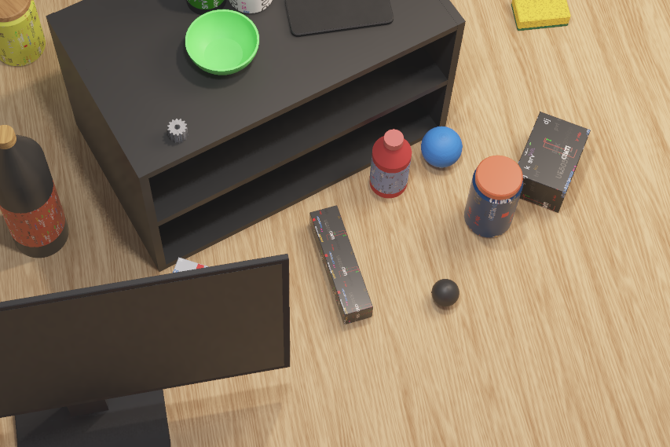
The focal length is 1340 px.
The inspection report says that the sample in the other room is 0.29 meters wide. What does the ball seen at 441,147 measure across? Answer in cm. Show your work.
Distance ≈ 213.6 cm
Endpoints: (421, 146), (462, 146)
Size in pixels = 462 - 421 = 41 px
Real size = distance × size in pixels / focal length = 213.6 × 41 / 1340 = 6.5 cm
